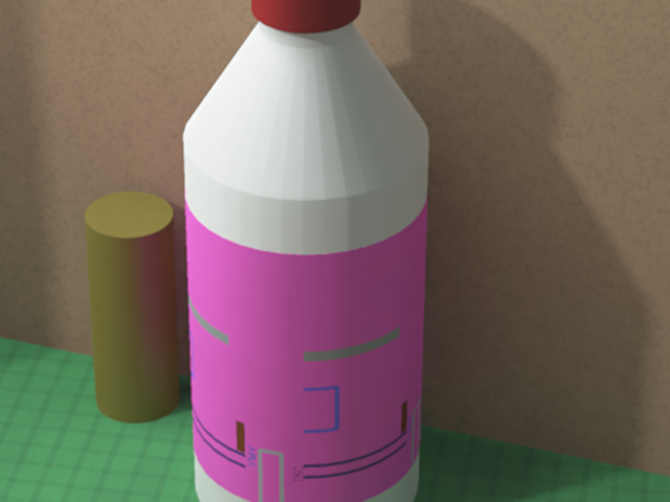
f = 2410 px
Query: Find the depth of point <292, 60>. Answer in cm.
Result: Somewhere near 65 cm.
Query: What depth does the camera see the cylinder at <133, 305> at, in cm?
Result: 74.5 cm from the camera.
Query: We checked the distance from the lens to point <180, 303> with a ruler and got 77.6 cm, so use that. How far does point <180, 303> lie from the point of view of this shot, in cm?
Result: The camera is 77.6 cm from point <180, 303>.
